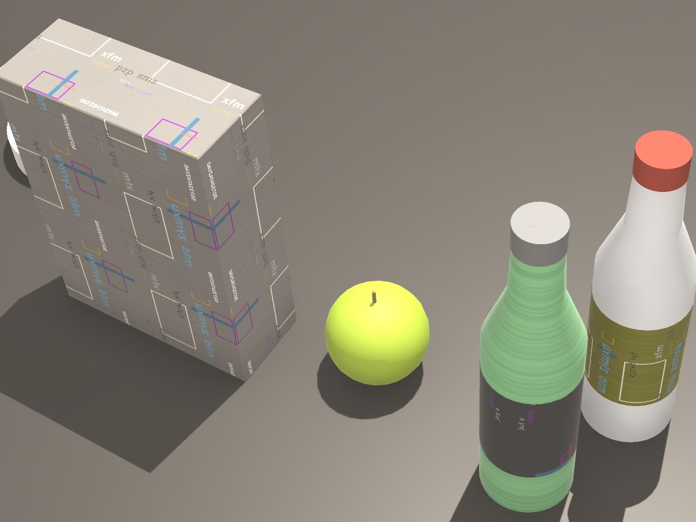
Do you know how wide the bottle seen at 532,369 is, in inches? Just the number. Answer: 2.3
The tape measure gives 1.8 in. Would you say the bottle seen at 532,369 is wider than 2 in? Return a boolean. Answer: False
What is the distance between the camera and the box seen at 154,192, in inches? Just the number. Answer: 24.7
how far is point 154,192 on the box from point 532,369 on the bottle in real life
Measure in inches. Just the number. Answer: 7.9
